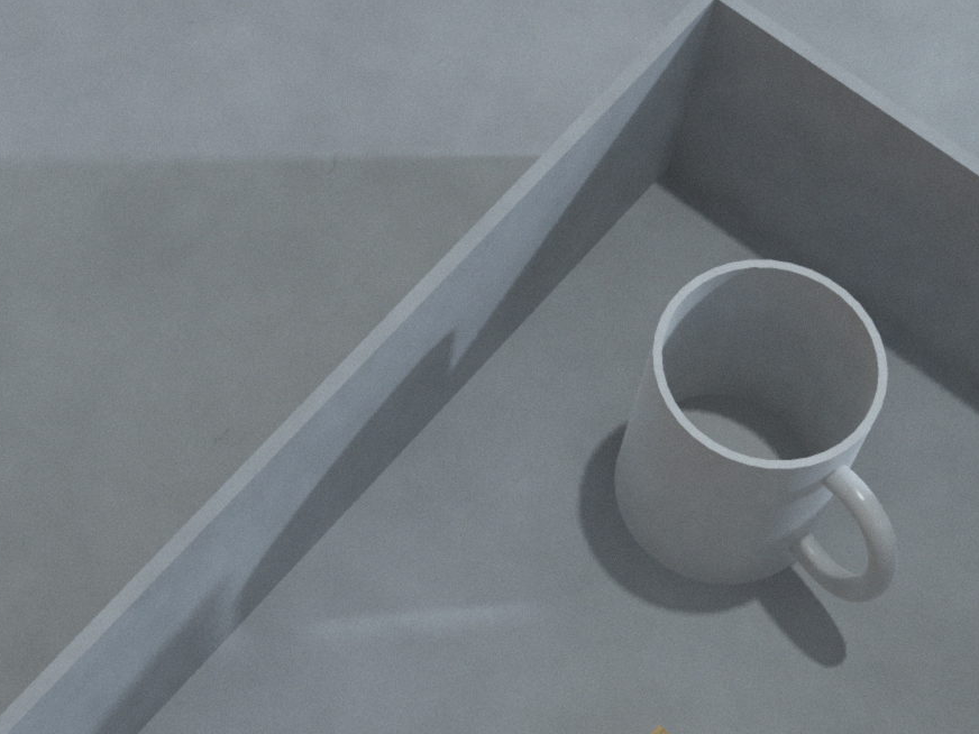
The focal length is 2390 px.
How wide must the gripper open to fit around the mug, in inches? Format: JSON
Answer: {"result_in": 3}
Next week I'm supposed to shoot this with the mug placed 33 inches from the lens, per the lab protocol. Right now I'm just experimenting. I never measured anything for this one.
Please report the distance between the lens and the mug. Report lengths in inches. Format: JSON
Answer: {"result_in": 35}
